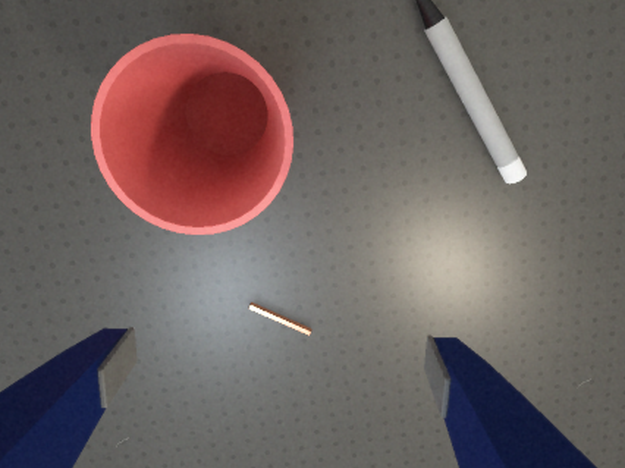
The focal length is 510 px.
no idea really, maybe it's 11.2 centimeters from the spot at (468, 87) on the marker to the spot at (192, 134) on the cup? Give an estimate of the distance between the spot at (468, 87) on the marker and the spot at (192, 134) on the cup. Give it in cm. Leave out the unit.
15.4
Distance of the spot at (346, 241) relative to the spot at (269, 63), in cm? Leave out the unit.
11.3
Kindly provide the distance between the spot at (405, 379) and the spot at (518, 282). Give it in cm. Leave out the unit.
9.9
